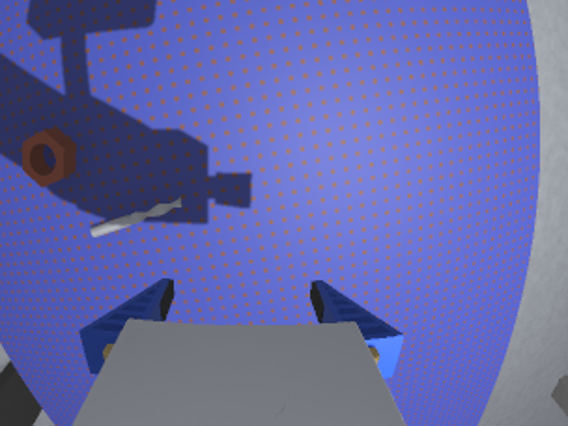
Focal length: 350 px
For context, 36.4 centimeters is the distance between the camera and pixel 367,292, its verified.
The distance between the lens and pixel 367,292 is 36.4 centimeters.
